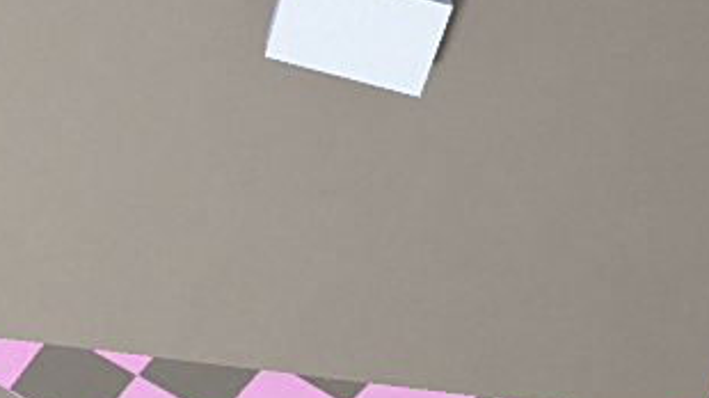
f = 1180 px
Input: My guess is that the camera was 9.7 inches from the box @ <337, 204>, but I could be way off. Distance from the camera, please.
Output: approximately 11.2 inches
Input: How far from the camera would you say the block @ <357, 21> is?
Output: approximately 9.9 inches
